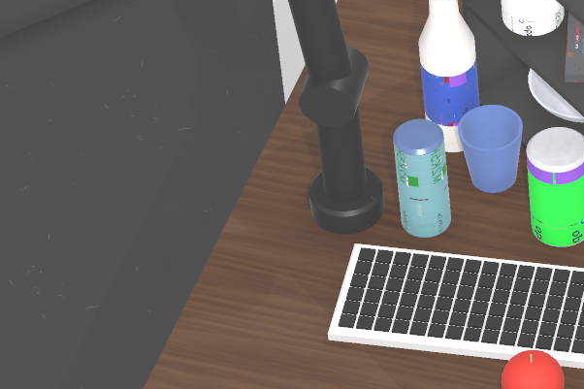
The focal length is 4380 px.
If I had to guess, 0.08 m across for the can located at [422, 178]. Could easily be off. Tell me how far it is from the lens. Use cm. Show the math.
Physical size ≈ 5.2 cm
Opposite edges: (397, 180), (447, 176)
Size in pixels = √((447 - 397)² + (180 - 176)²) = 50 px
Depth = focal length · physical size / size in pixels = 4380 · 5.2 / 50 = 455.5 cm
